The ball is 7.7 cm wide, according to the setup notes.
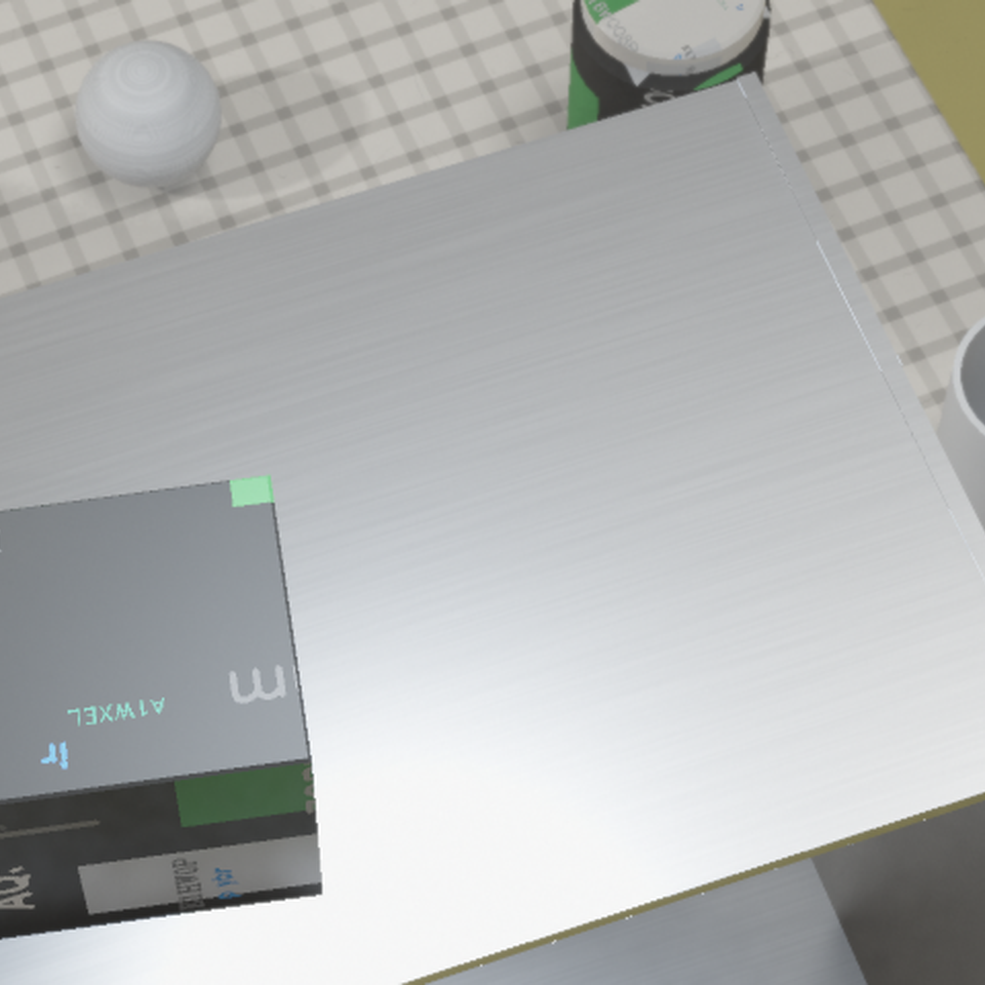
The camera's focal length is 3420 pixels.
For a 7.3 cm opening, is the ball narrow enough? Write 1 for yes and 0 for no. 0
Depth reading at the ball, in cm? 180
